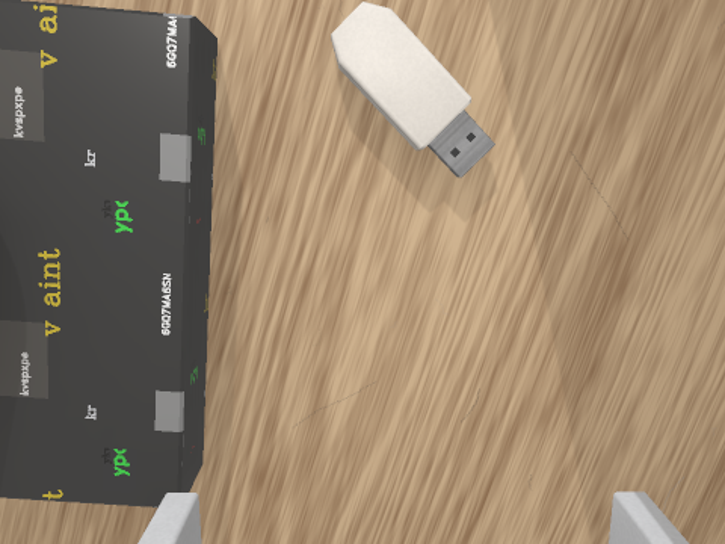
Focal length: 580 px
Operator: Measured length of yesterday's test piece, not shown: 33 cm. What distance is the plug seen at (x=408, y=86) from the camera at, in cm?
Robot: 13.9 cm
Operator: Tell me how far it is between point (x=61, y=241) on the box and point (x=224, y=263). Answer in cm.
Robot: 4 cm
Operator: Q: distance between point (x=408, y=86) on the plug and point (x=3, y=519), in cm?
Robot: 16.6 cm
